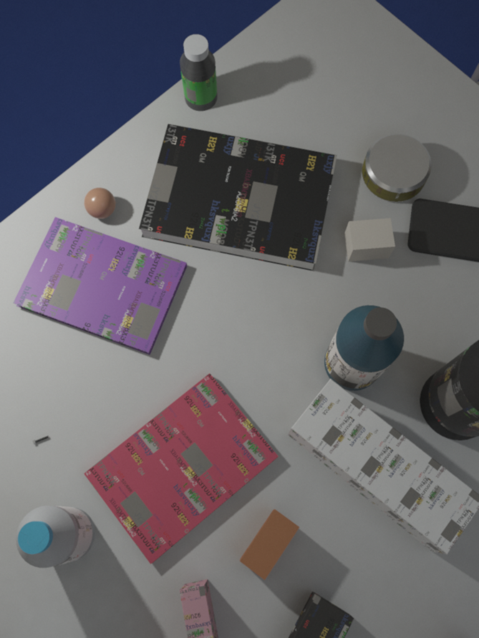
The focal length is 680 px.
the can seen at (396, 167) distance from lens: 34.1 inches
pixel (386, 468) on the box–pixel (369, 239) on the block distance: 11 inches
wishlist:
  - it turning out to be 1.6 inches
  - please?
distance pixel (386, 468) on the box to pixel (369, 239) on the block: 11 inches
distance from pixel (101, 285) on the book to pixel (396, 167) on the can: 15.9 inches
